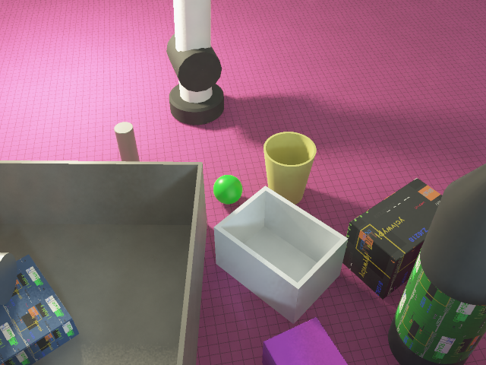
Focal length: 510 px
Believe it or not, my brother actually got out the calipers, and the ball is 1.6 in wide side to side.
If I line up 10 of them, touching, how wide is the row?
16 in.
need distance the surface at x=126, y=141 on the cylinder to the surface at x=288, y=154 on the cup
9.7 in.
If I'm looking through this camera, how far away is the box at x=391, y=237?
24.2 in.
